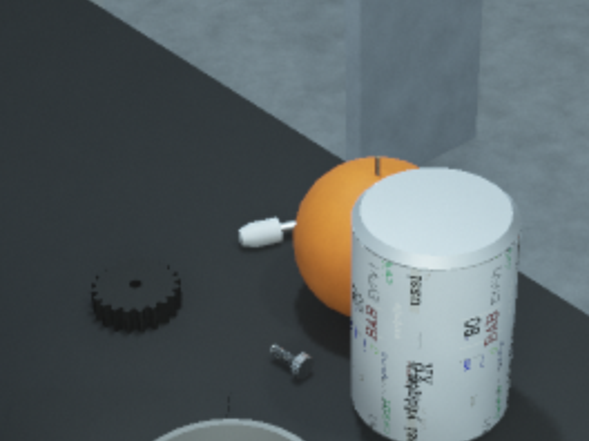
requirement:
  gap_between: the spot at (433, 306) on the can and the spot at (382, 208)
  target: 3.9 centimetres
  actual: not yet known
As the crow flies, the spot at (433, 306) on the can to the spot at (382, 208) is 5 centimetres.
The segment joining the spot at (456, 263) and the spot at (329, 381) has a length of 13 centimetres.
